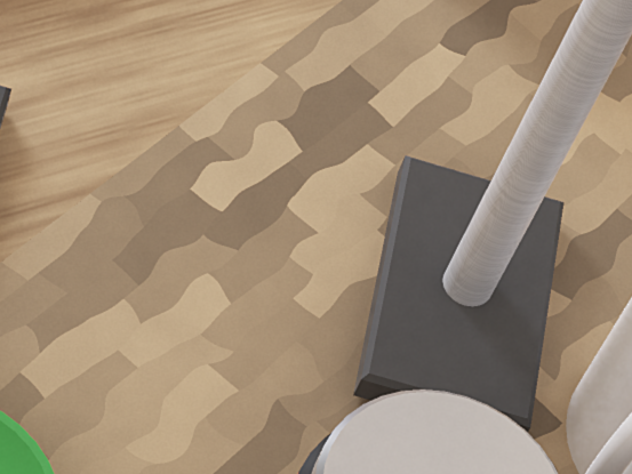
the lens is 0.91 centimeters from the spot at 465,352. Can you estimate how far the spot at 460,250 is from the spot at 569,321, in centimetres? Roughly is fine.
Approx. 6 centimeters
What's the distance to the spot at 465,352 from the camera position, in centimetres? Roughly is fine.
I think there's been a mix-up: it looks like 96 centimeters, not 0.91 centimeters.
